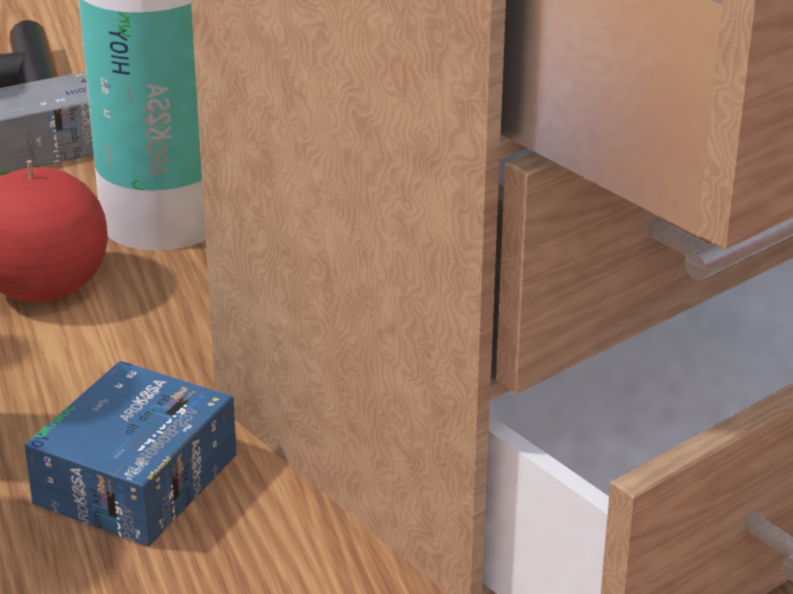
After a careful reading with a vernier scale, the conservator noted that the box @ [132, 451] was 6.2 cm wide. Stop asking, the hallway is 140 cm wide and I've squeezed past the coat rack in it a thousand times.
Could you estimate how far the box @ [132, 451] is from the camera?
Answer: roughly 60.2 cm
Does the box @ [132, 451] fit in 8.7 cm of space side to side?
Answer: yes
